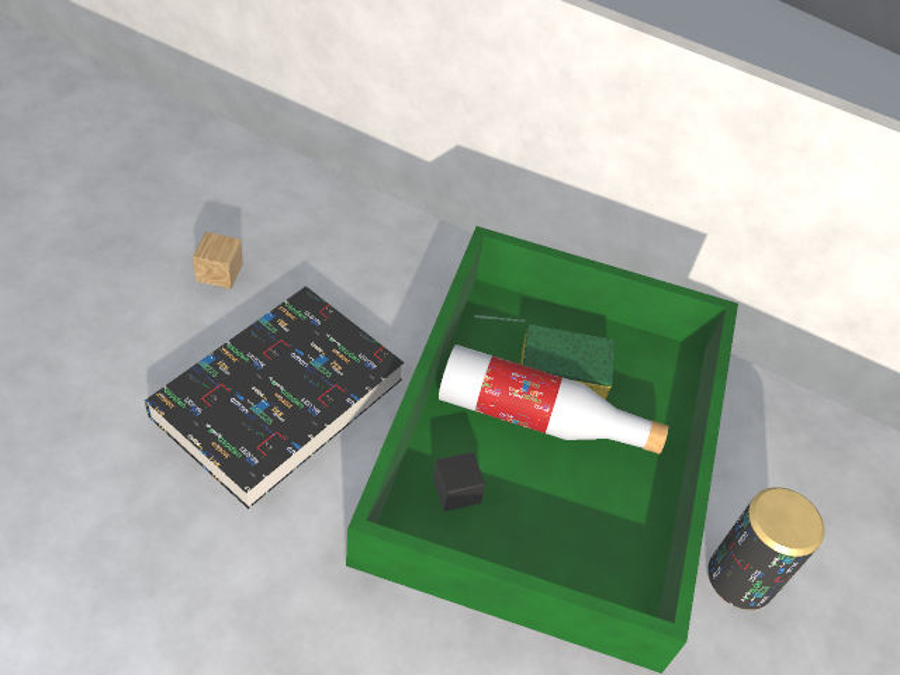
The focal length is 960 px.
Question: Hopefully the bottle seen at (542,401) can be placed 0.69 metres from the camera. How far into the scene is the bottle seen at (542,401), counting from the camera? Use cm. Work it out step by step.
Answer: Real span ≈ 23.1 cm
Opposite edges: (444, 371), (664, 440)
Span in the image = sqrt((664 - 444)^2 + (440 - 371)^2) = 231 px
Depth = focal length * real span / span in the image = 960 * 23.1 / 231 = 96.0 cm
